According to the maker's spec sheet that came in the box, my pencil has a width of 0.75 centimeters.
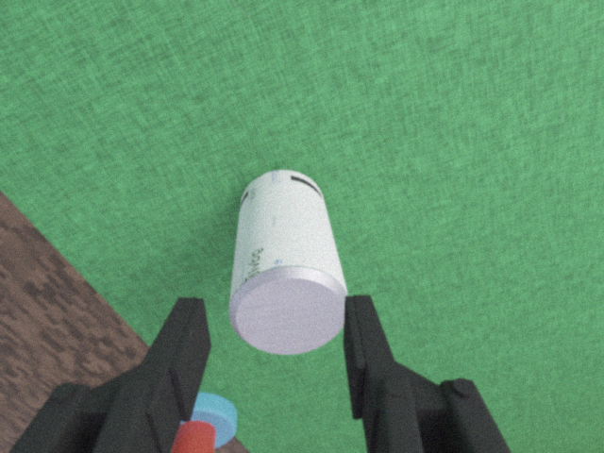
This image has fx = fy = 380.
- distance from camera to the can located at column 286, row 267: 19.1 centimeters
